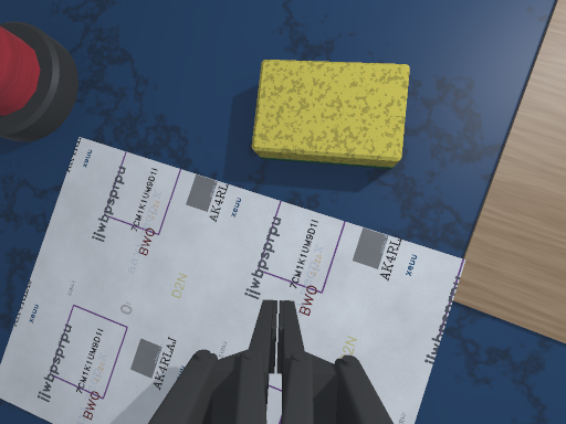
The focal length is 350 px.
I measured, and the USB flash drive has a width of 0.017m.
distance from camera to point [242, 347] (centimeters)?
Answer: About 24.1cm from the camera.
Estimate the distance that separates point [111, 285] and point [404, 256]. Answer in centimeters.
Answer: They're about 21.3cm apart.
